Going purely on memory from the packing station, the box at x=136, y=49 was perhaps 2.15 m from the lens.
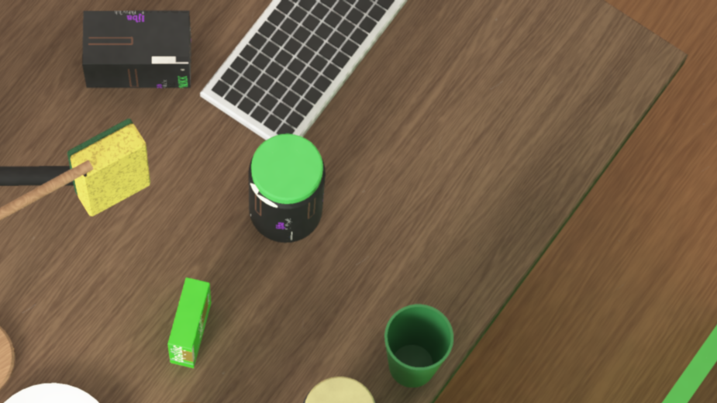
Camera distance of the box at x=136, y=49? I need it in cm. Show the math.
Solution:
True size ≈ 12.6 cm
Edge pixels: (82, 49), (190, 49)
Size in pixels = 190 - 82 = 108 px
Focal length ≈ 2110 px
Depth = focal length × true size / size in pixels = 2110 × 12.6 / 108 = 246.2 cm
